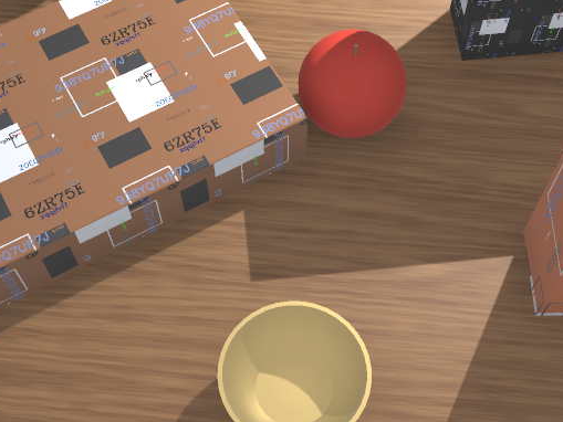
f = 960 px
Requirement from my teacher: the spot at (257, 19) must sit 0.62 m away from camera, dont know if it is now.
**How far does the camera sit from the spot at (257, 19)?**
0.801 m.

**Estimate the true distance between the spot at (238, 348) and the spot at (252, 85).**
0.194 m.

